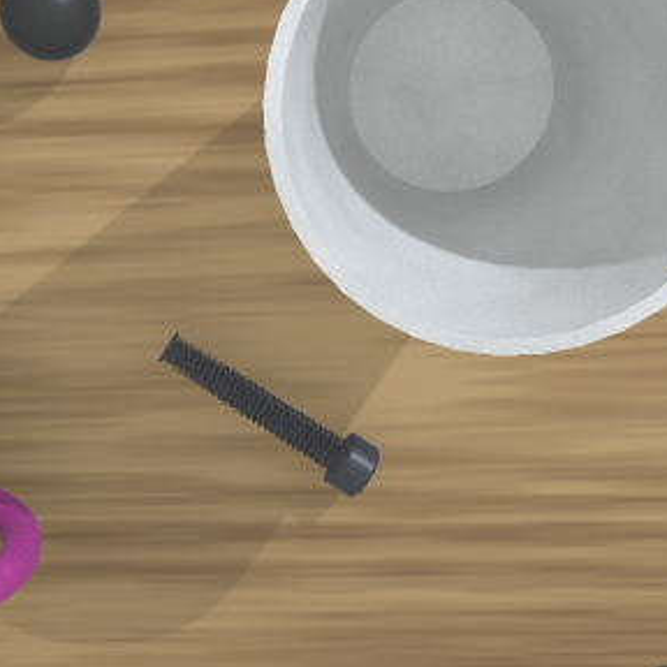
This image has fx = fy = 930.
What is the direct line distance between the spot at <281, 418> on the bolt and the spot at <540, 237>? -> 91mm
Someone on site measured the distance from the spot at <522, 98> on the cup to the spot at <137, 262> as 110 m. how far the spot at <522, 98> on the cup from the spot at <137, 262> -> That 110 m doesn't fit this picture. I'd estimate 112mm.
